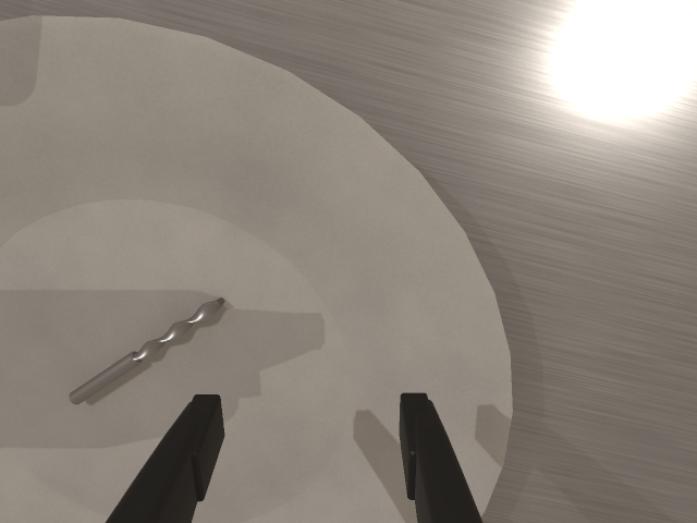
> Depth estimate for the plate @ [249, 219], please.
167 mm
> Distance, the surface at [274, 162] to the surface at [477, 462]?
117 mm
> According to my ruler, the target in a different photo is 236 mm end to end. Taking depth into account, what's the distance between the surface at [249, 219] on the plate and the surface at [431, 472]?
96 mm
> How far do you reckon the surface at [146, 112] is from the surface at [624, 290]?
158 mm
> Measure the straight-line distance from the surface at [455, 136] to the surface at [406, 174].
30 mm
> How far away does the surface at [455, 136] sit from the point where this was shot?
161 mm
